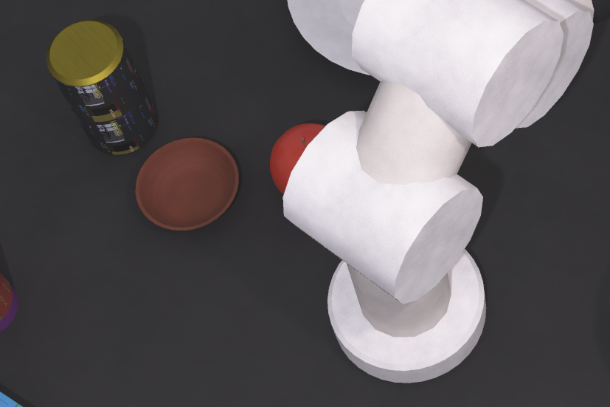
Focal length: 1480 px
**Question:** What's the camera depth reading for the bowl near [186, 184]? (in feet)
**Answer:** Roughly 4.3 feet from the viewpoint.

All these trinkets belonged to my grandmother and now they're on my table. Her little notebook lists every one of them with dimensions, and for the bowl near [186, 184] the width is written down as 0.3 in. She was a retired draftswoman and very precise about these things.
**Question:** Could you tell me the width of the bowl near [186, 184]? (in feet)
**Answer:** 0.3 in can't be right. It looks like about 0.3 feet.

